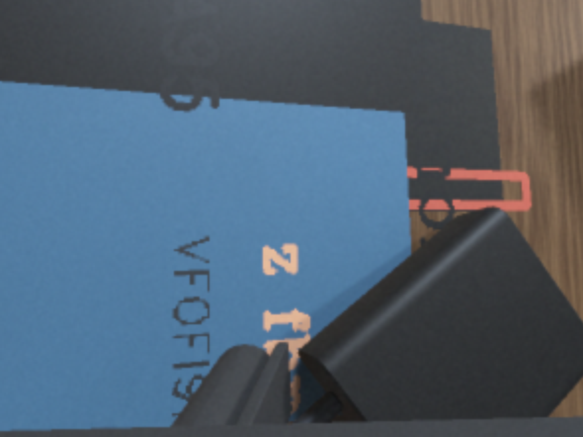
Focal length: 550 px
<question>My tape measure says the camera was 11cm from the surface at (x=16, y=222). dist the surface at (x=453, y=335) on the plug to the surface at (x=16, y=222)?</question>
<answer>It comes to 8.1cm.</answer>
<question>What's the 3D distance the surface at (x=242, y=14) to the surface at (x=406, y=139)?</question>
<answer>4.5cm</answer>
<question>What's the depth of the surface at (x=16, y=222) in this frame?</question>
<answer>11cm, as you mentioned.</answer>
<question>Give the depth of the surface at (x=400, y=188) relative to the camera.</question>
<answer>That's 12.4cm.</answer>
